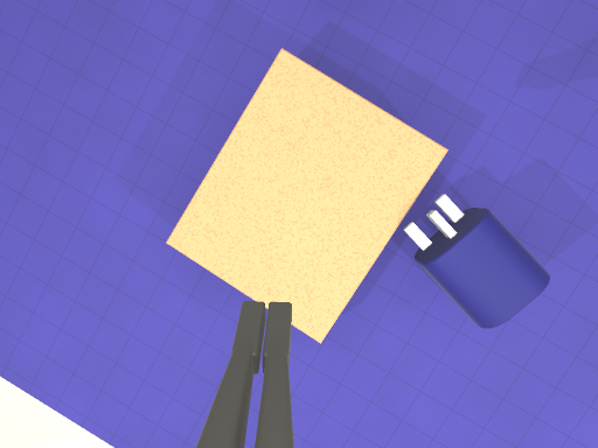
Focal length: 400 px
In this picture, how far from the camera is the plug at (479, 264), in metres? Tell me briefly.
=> That's 0.183 meters.
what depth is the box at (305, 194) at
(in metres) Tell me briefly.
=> 0.205 meters or so.
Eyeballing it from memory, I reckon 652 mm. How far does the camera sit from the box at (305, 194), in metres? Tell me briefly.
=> 0.205 meters or so.
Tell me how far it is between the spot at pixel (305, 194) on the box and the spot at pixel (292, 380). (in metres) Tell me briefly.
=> Approximately 0.115 meters.
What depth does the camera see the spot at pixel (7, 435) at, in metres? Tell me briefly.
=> About 1.268 meters from the camera.
